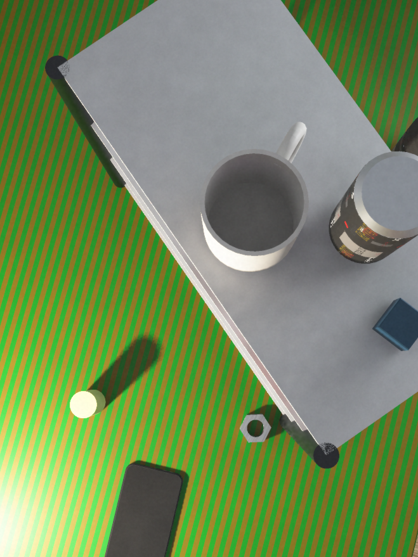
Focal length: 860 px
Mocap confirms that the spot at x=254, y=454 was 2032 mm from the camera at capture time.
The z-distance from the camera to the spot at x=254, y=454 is 2032 mm.
